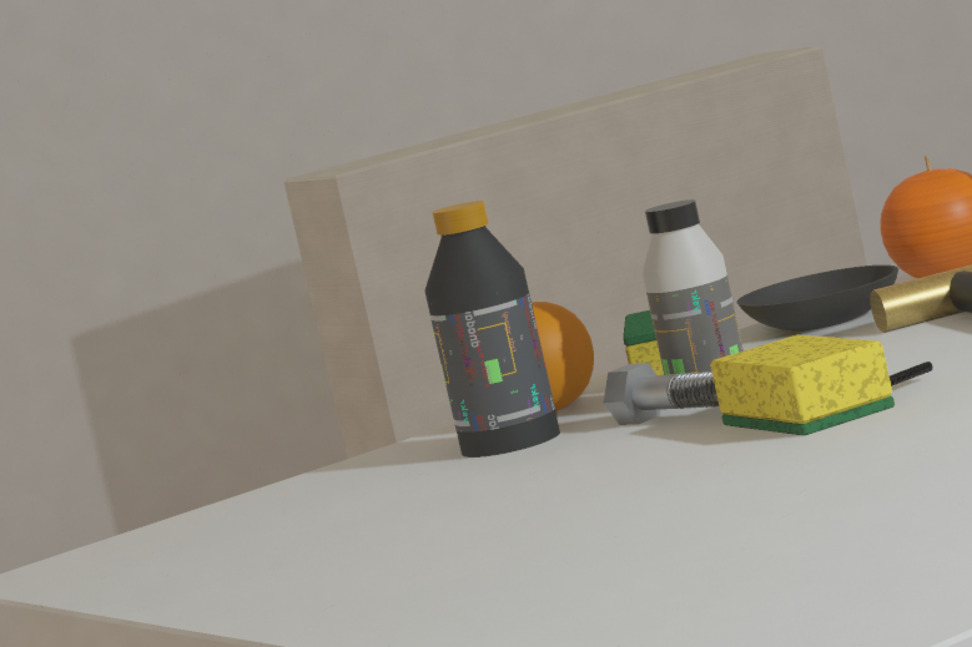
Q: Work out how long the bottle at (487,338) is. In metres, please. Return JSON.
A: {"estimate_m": 0.14}
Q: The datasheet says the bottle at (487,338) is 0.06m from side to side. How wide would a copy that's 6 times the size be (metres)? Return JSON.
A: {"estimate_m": 0.36}
